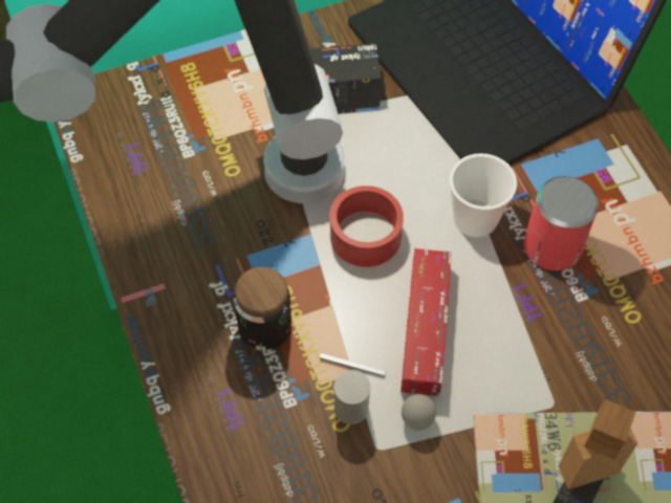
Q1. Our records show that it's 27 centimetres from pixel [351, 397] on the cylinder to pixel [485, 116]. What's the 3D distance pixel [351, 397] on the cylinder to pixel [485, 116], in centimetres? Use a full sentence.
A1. Measured in 3D, the distance from pixel [351, 397] on the cylinder to pixel [485, 116] is 27 centimetres.

